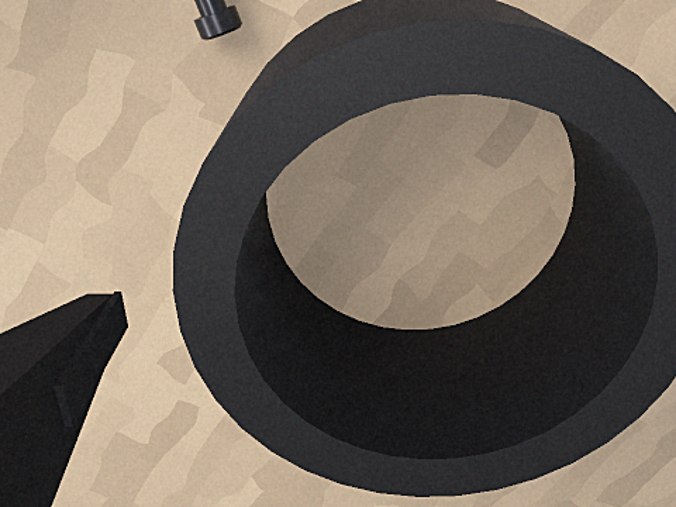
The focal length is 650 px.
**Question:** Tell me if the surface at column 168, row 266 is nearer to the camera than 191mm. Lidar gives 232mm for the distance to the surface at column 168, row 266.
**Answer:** Nope

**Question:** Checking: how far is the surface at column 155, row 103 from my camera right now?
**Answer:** Roughly 205mm

